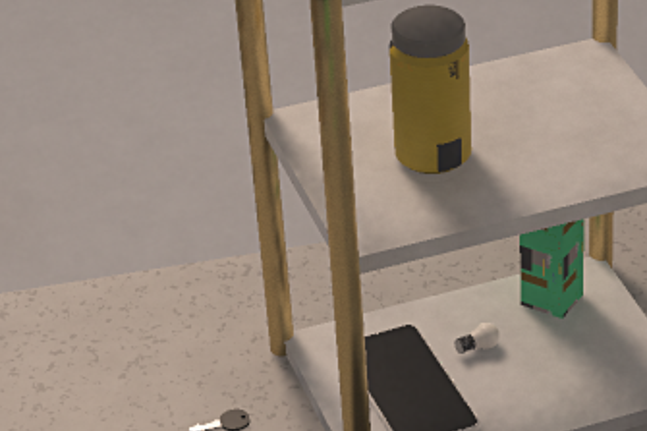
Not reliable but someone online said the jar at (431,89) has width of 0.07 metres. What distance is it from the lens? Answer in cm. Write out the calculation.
Actual span ≈ 5.7 cm
Edge pixels: (392, 91), (467, 88)
Span in pixels = √((467 − 392)² + (91 − 88)²) = 75 px
Focal length ≈ 2320 px
Depth = focal length × actual span ÷ span in pixels = 2320 × 5.7 ÷ 75 = 176.3 cm
